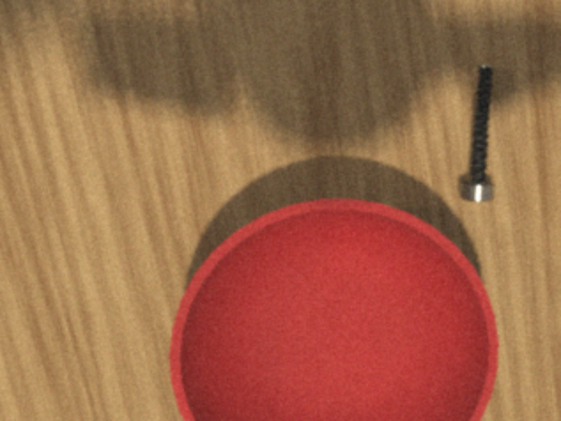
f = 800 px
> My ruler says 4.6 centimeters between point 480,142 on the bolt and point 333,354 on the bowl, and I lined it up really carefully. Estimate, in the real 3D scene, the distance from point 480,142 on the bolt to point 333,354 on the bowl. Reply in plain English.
Based on your figure, 4.6 centimeters.
